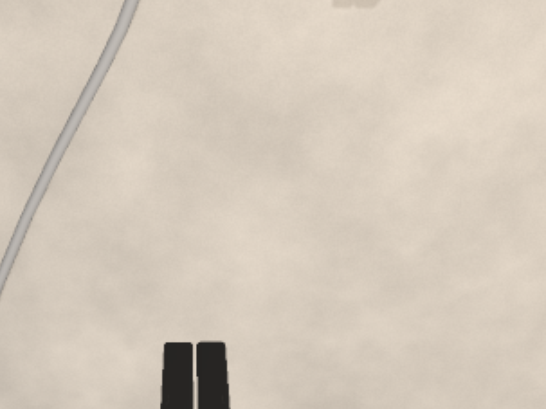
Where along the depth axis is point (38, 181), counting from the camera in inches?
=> Point (38, 181) sits about 8.9 inches away.
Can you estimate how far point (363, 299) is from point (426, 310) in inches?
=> approx 1.2 inches
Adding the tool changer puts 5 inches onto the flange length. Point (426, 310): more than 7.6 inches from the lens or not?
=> yes
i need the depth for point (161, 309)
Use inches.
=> Around 10.7 inches.
